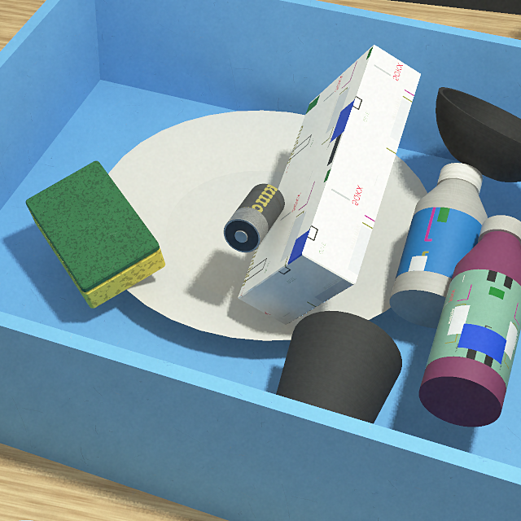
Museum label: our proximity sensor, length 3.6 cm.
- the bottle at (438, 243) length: 12 cm.
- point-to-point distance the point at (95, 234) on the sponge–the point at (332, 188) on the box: 17.3 cm.
